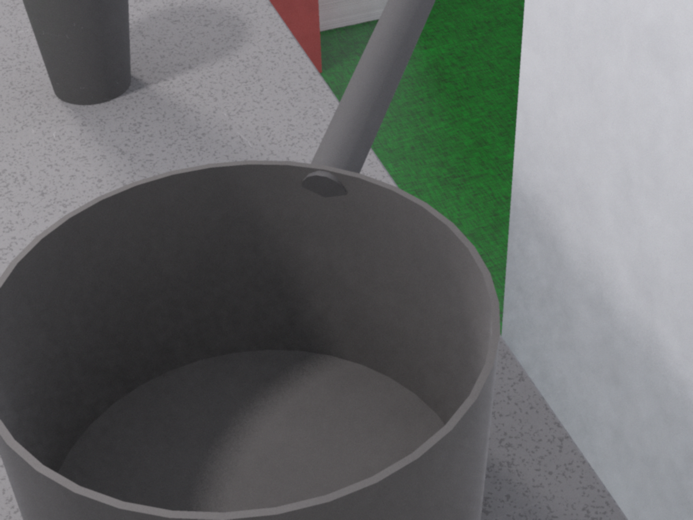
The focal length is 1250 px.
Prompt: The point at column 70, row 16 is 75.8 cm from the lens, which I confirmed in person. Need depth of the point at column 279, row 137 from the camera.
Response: The camera is 77.3 cm from the point at column 279, row 137.

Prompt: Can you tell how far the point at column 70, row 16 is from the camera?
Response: 75.8 cm.

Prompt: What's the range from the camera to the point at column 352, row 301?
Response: The camera is 58.9 cm from the point at column 352, row 301.

